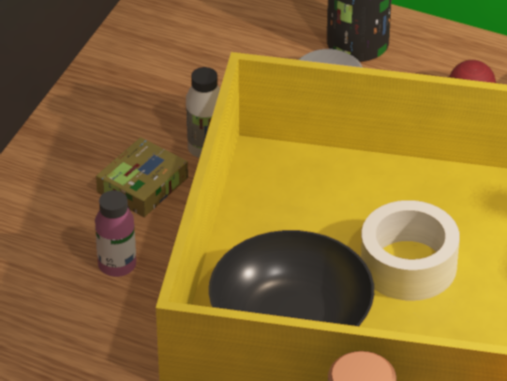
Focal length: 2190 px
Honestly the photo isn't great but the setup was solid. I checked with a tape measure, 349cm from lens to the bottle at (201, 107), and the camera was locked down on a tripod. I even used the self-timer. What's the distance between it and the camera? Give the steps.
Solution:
Distance ≈ 349.0 cm (from the question)
There's nothing to calculate: the depth is 349.0 cm.
